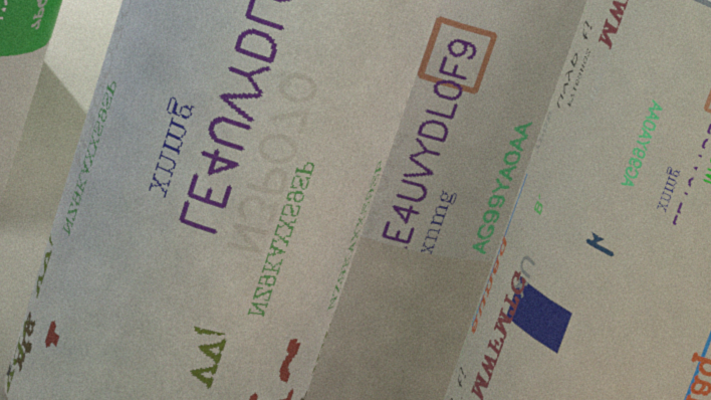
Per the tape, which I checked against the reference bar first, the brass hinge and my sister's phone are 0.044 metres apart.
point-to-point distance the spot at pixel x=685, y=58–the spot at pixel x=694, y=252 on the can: 0.032 metres.
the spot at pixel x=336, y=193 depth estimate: 0.475 metres.
